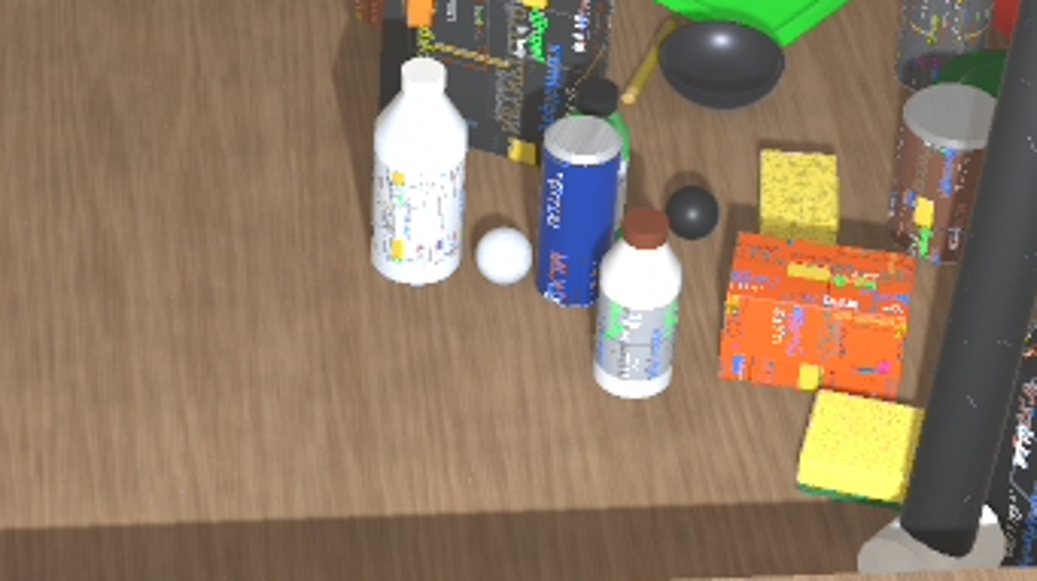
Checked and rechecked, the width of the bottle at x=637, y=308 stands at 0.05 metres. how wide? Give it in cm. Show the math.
Physical size ≈ 5.0 cm, as given
Answer: 5.0 cm
